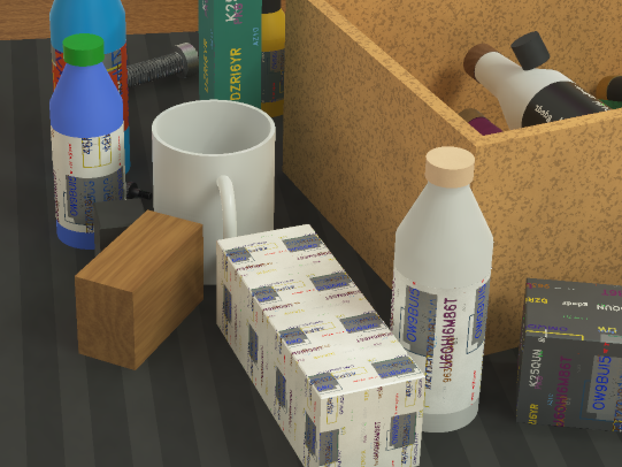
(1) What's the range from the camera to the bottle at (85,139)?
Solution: ~49.5 inches.
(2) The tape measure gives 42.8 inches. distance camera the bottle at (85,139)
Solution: 42.8 inches.
